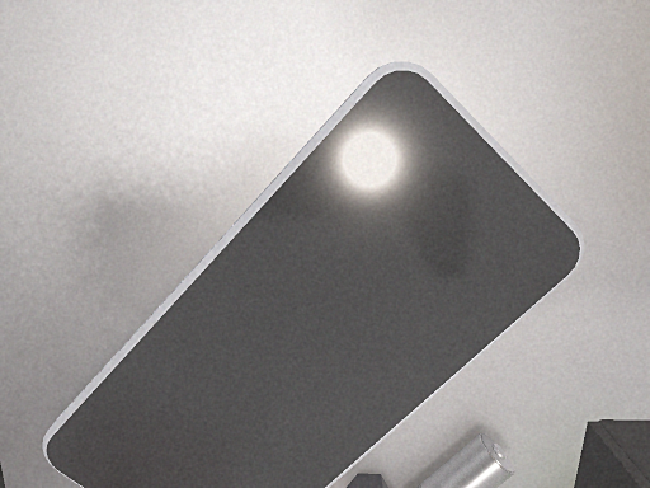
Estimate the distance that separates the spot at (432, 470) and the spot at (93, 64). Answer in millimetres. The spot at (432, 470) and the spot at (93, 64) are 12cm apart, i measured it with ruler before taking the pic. 120 mm.
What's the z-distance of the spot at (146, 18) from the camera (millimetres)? 97 mm.
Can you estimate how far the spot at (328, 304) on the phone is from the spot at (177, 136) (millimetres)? 46 mm.
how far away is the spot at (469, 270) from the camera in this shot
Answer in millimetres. 106 mm.
